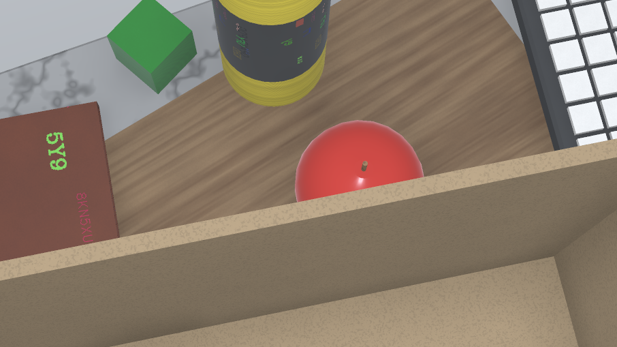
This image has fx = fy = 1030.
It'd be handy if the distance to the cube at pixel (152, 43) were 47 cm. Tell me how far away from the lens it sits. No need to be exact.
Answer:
57 cm
